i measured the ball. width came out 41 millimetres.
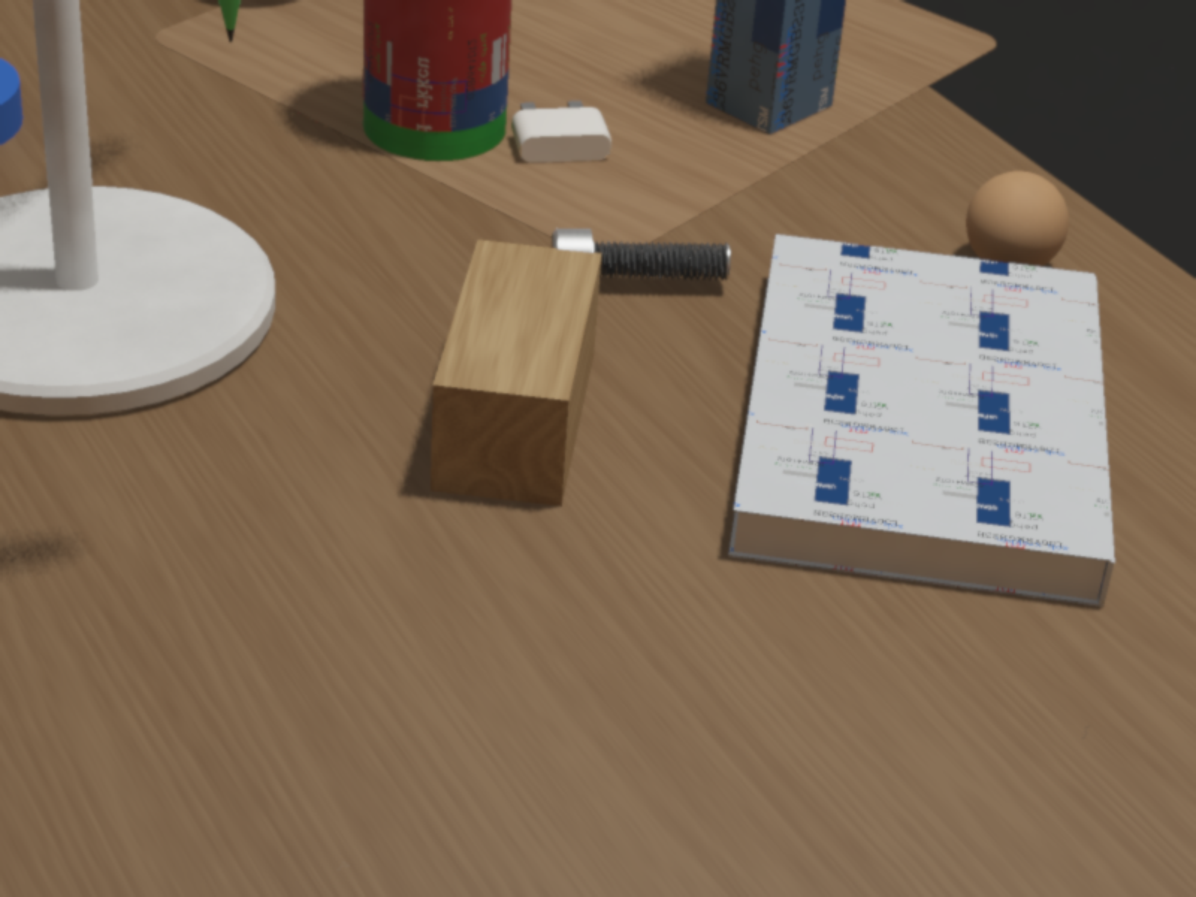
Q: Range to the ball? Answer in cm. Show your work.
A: True size ≈ 4.1 cm (given)
Endpoints: (968, 211), (1067, 224)
Size in the image = √((1067 - 968)² + (224 - 211)²) = 100 px
Focal length ≈ 2370 px
Depth = focal length × true size / size in the image = 2370 × 4.1 / 100 = 97.2 cm
